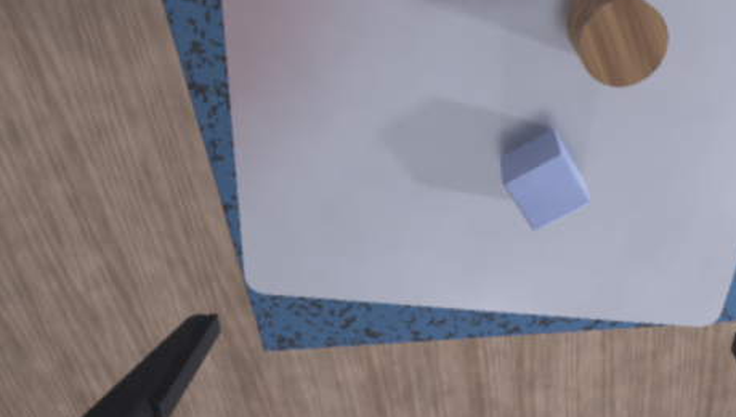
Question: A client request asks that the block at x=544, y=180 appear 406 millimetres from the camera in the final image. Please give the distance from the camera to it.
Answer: 335 millimetres

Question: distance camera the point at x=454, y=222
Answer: 396 millimetres

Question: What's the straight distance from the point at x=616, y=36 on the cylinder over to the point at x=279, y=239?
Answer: 242 millimetres

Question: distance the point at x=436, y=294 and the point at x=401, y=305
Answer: 26 millimetres

